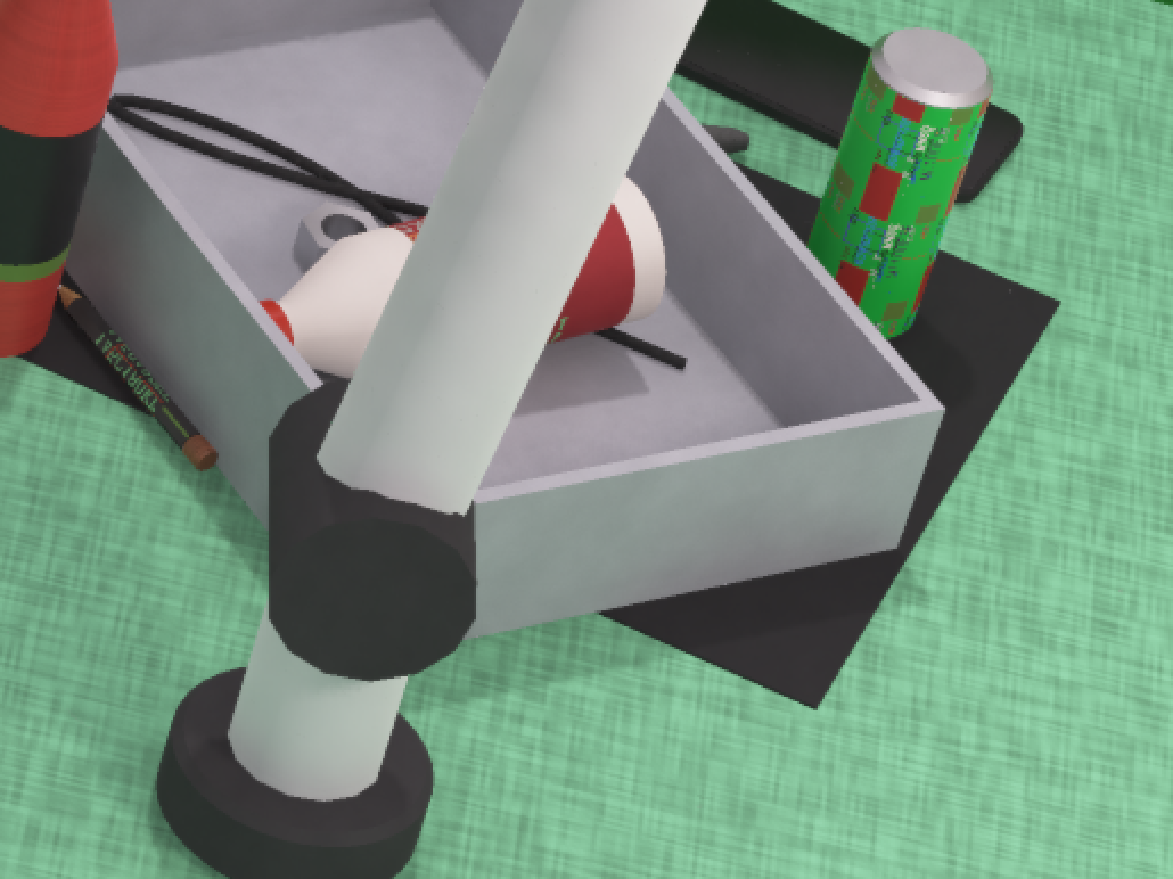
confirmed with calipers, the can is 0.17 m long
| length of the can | 0.17 m |
